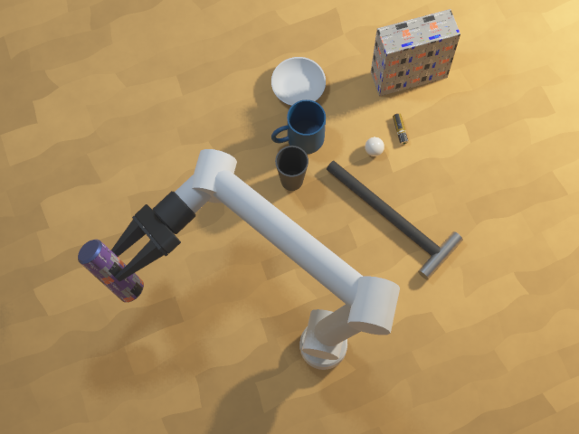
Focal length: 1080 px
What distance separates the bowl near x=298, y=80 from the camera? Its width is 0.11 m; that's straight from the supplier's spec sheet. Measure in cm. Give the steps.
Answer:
Actual size = 11.0 cm (given)
Edges: (271, 85), (324, 75)
Apparent size = sqrt((324 - 271)**2 + (85 - 75)**2) = 54 px
Distance = focal length * actual size / apparent size = 1080 * 11.0 / 54 = 220.0 cm
